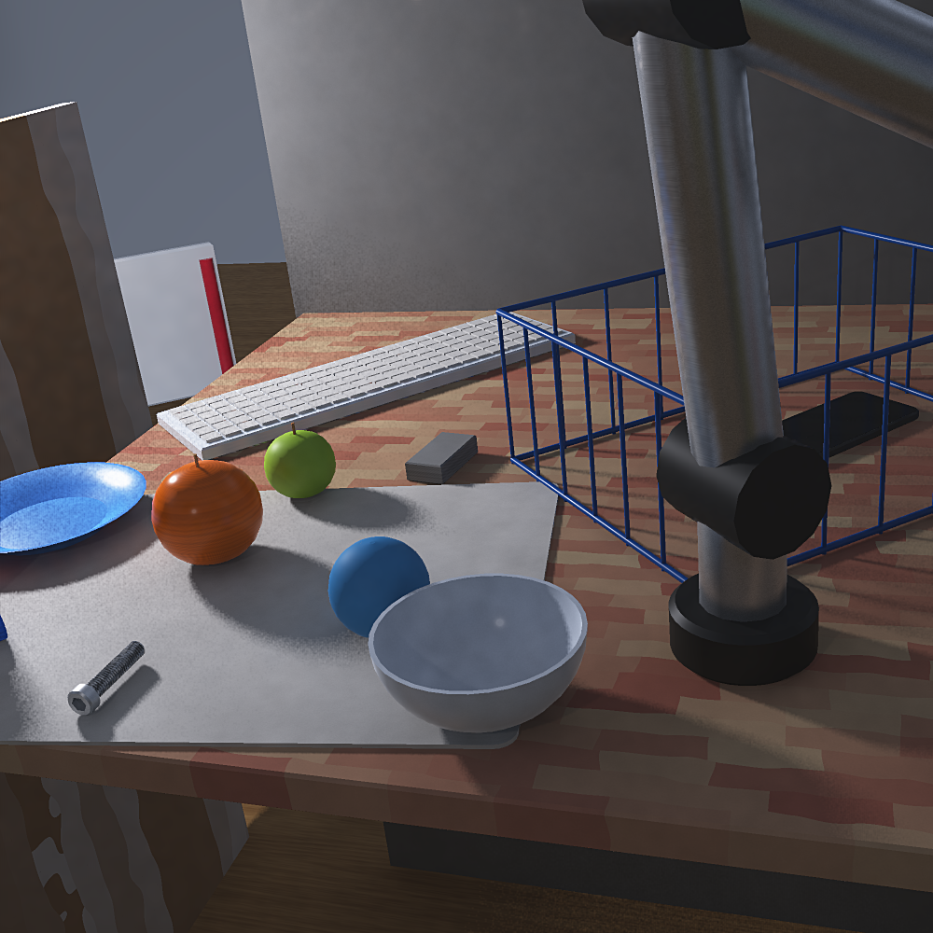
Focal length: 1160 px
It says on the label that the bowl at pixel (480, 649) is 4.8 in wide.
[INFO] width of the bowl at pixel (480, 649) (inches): 4.8
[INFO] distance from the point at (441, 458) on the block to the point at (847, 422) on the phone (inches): 13.6
